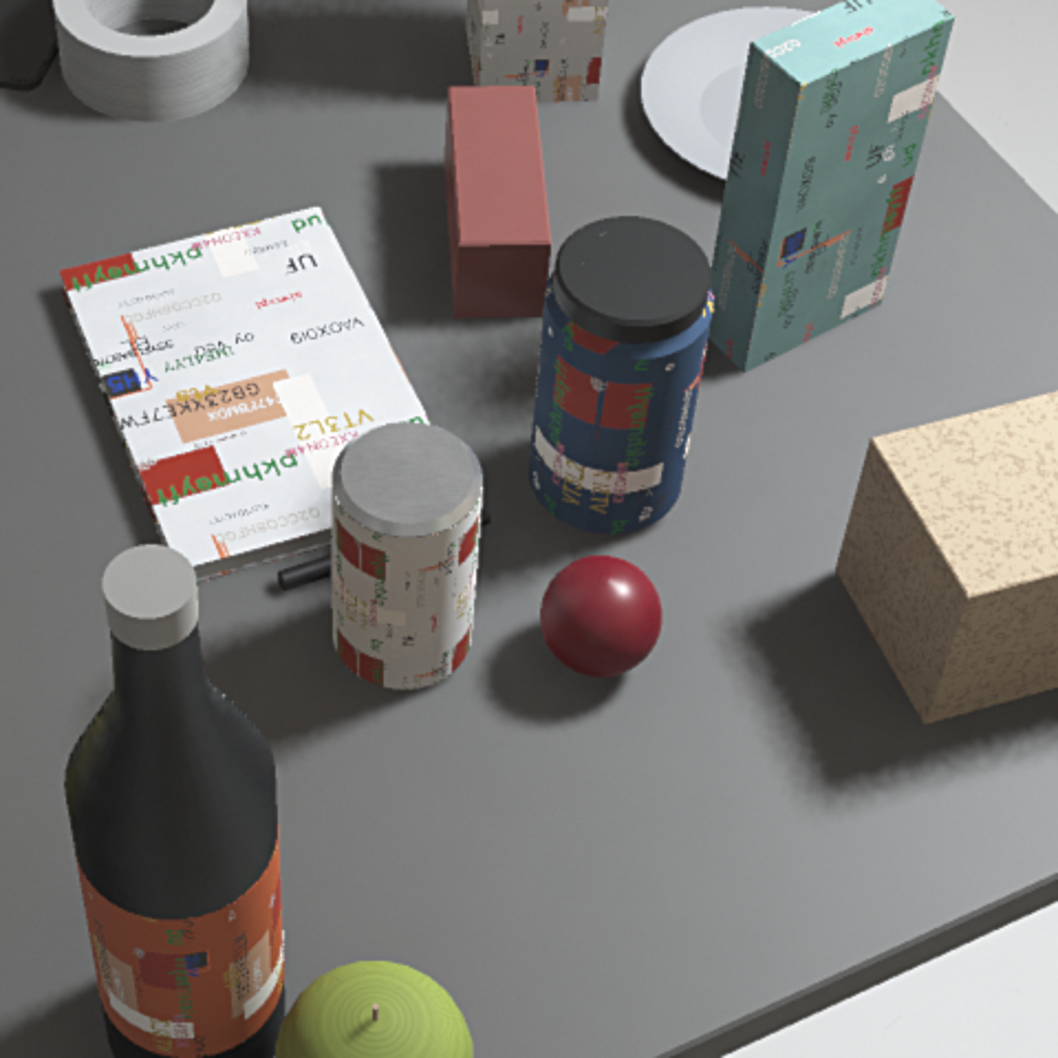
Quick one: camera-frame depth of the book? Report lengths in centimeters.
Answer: 118.3
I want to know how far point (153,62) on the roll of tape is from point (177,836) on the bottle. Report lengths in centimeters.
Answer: 62.2
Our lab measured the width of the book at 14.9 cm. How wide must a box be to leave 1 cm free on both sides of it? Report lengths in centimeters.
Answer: 16.9
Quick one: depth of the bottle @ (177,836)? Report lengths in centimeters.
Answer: 79.7
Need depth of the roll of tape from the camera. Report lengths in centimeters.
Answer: 129.4
